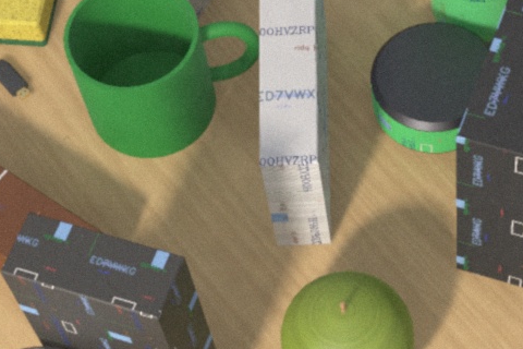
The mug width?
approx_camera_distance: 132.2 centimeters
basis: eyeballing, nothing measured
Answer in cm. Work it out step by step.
Depth ≈ 104.6 cm
Opposite edges: (74, 9), (214, 111)
Size in pixels = √((214 − 74)² + (111 − 9)²) = 173 px
Focal length ≈ 1610 px
Physical size = depth × size in pixels ÷ focal length = 104.6 × 173 ÷ 1610 = 11.2 cm
